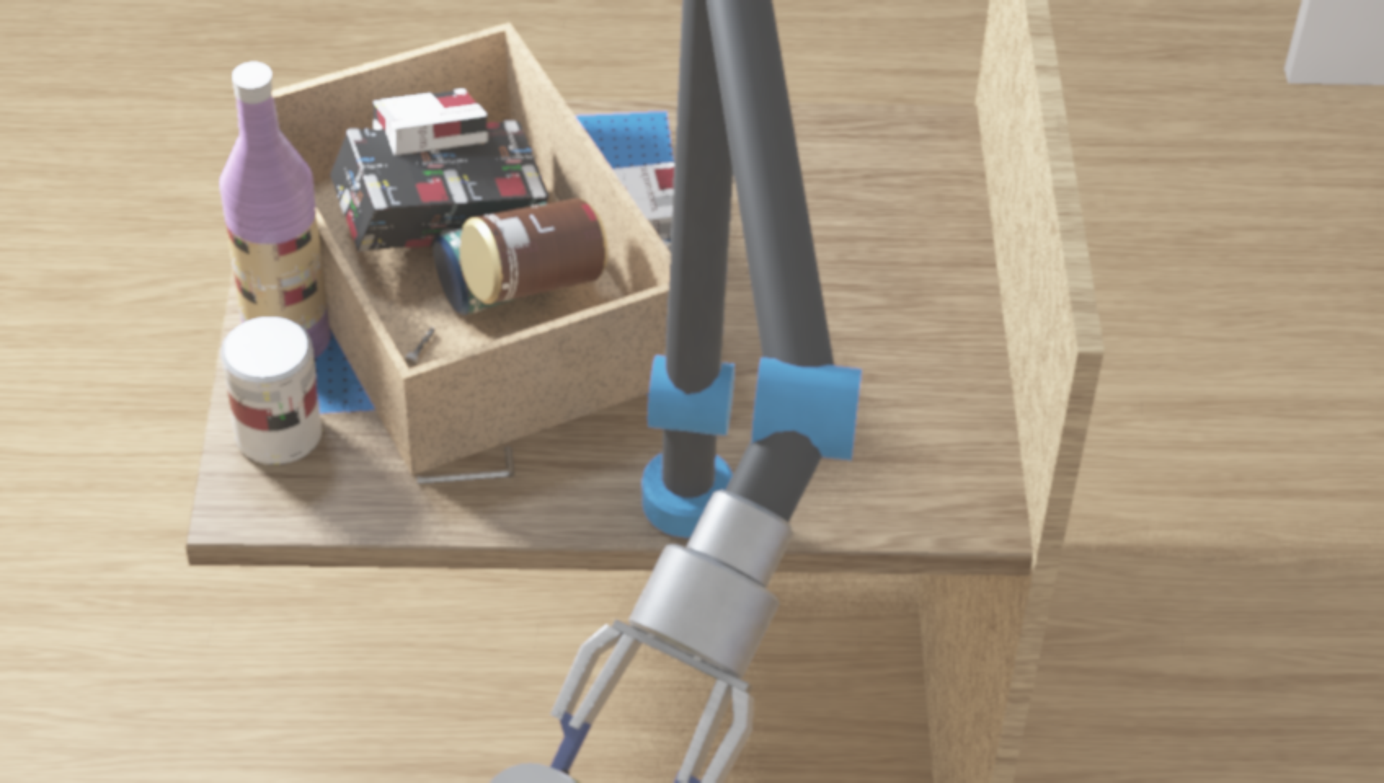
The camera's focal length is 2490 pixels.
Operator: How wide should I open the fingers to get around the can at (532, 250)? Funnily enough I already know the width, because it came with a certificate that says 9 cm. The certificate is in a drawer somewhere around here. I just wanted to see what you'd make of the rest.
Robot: Width-wise, the can at (532, 250) comes in at 9 cm.
